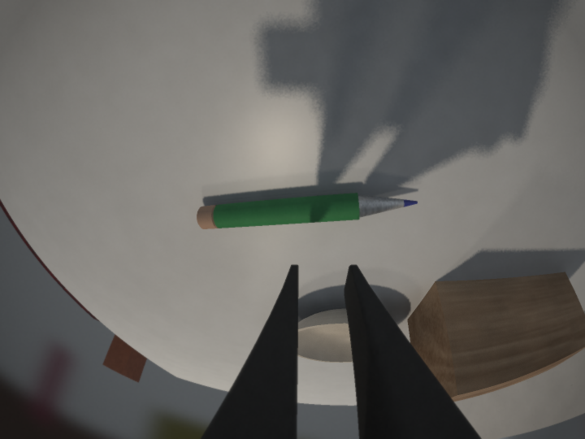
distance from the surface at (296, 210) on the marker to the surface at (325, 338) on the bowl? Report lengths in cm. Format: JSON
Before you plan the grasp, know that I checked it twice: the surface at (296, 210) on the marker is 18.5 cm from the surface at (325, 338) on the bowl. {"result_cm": 18.5}
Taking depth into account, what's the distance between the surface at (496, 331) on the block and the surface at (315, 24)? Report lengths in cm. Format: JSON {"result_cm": 22.5}
